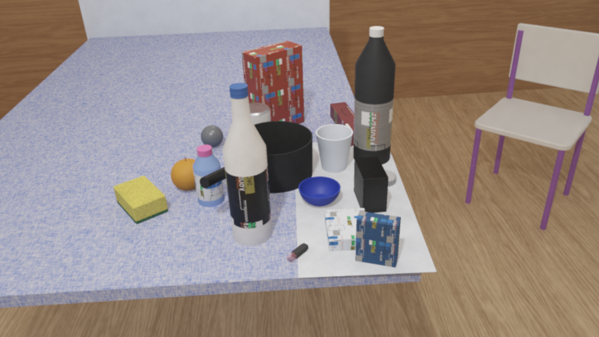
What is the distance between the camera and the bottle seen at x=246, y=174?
Around 884mm
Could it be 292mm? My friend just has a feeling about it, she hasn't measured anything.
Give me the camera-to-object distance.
Around 884mm
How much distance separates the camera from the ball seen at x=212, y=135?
Around 1278mm
